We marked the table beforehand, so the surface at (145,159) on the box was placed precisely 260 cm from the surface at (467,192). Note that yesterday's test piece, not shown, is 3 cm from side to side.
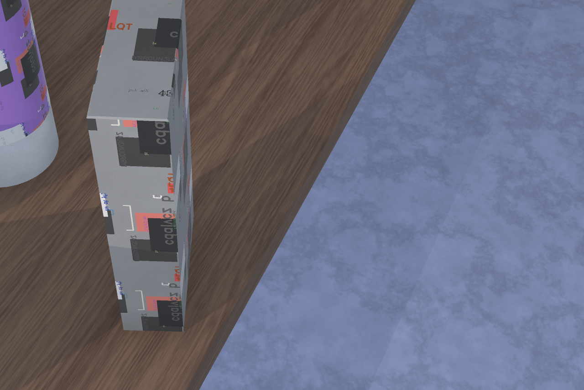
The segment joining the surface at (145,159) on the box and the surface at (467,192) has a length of 260 cm.
